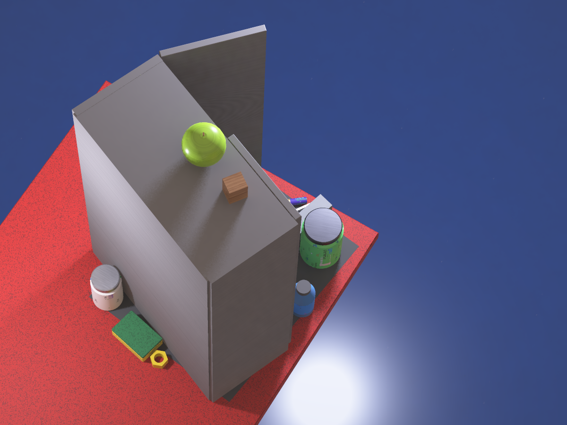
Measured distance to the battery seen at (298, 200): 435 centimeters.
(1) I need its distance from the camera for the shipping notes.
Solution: 435 centimeters
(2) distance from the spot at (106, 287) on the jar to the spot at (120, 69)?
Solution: 134 centimeters
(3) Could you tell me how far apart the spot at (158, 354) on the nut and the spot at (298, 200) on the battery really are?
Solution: 45 centimeters
